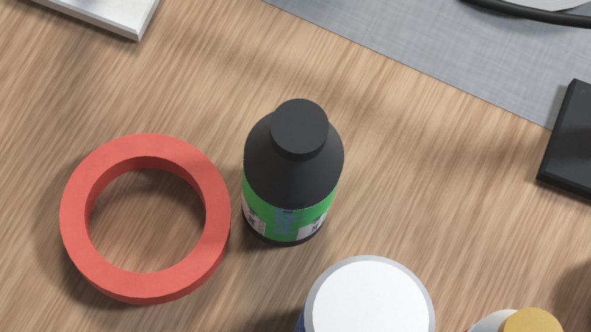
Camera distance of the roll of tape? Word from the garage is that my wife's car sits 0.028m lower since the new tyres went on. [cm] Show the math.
Actual span ≈ 10.6 cm
Opposite edges: (60, 219), (230, 219)
Apparent span = 230 - 60 = 170 px
Focal length ≈ 980 px
Depth = focal length · actual span / apparent span = 980 · 10.6 / 170 = 61.1 cm
